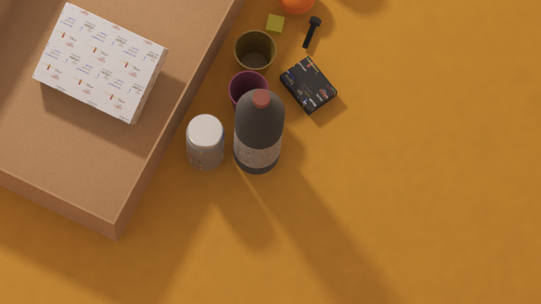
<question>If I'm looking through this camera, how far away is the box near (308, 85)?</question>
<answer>Around 3.2 m.</answer>
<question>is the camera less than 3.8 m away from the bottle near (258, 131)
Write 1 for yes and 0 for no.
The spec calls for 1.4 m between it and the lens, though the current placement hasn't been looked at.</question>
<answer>1.</answer>
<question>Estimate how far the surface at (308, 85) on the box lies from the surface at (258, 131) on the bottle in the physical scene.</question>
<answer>Around 0.3 m.</answer>
